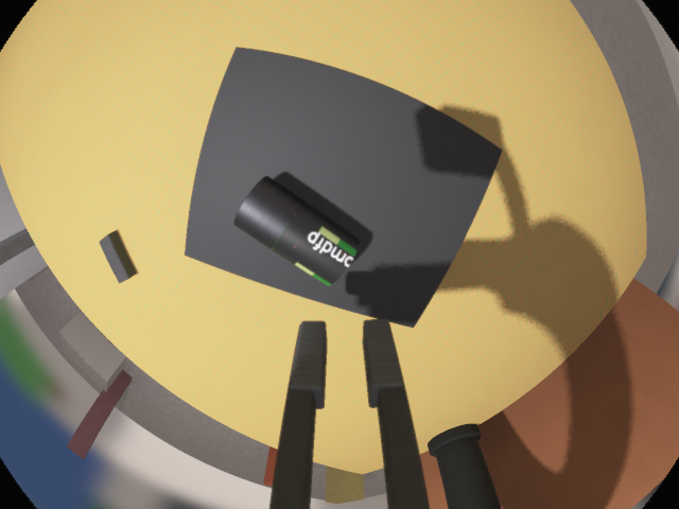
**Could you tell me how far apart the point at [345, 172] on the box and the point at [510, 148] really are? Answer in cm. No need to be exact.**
13 cm

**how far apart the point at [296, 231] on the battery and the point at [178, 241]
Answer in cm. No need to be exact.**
13 cm

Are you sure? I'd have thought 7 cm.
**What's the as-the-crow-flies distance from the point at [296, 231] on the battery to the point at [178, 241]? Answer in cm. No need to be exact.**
13 cm

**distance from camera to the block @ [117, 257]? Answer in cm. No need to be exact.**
15 cm

